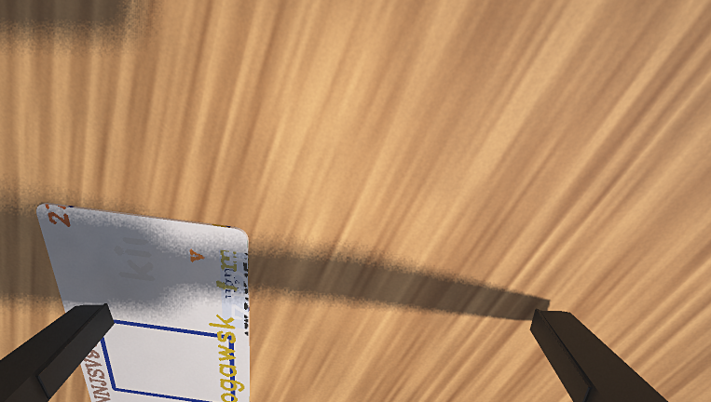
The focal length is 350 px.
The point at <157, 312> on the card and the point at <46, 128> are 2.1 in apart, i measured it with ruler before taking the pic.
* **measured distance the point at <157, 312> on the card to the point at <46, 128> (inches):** 2.1
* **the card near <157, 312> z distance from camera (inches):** 3.8
